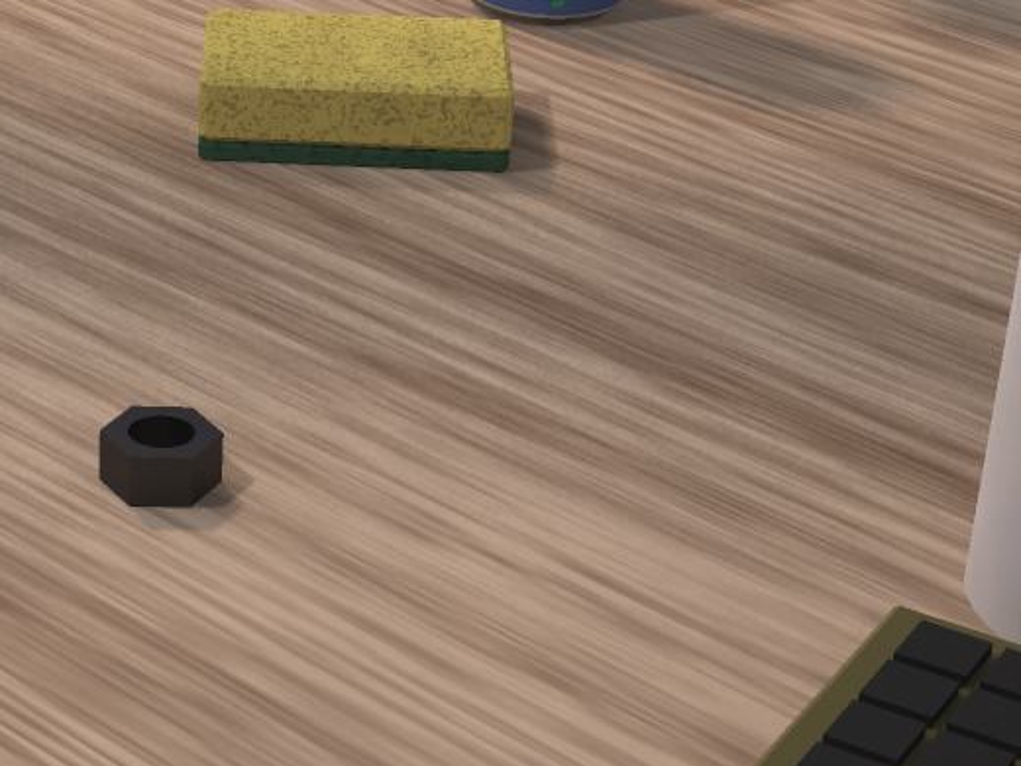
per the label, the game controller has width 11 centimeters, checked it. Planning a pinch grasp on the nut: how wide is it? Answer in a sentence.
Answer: Edge to edge, the nut spans 2.9 centimeters.
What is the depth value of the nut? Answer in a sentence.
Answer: Along the camera's viewing axis, the nut is 72.9 centimeters out.
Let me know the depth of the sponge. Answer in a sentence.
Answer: The camera is separated from the sponge by 90.2 centimeters.
